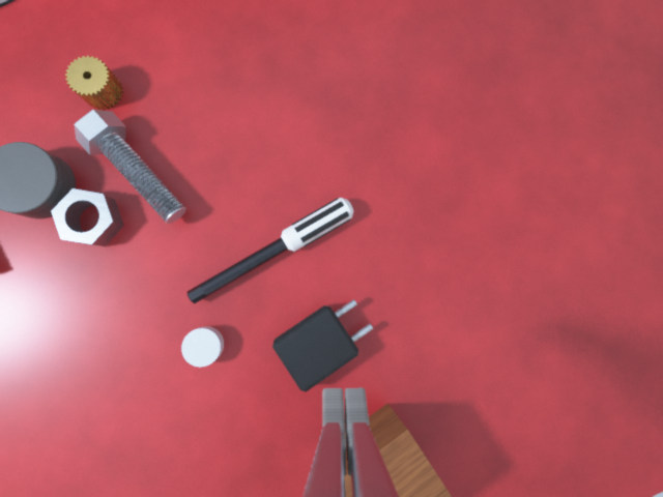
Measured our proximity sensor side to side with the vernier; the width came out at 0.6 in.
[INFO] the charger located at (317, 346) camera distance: 9.7 in
